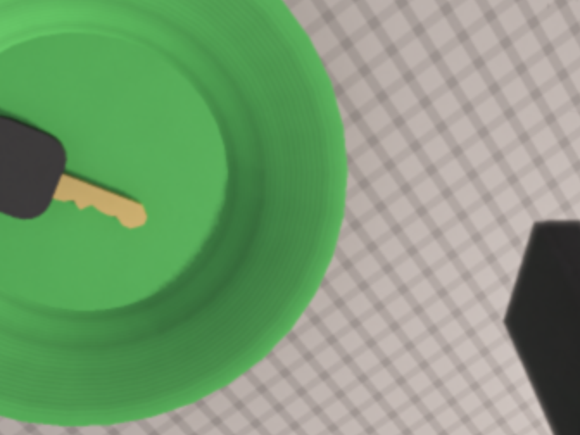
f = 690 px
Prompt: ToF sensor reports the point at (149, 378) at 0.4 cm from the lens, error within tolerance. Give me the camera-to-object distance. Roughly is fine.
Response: 0.4 cm can't be right. It looks like about 21 cm.

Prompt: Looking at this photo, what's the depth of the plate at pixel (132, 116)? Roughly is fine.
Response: 19 cm

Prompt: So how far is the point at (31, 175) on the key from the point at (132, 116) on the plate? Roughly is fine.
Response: 3 cm

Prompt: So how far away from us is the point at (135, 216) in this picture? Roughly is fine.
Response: 20 cm

